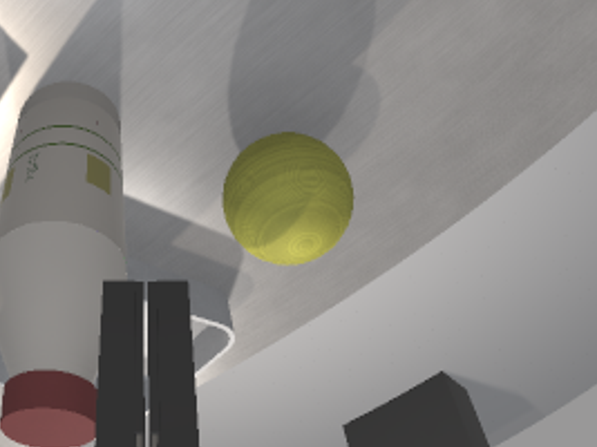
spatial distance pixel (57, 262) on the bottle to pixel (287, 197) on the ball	11.5 centimetres
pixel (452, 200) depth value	37.7 centimetres
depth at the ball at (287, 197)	25.4 centimetres
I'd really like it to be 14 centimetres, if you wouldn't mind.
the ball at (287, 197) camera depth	25.4 centimetres
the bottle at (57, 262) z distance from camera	16.7 centimetres
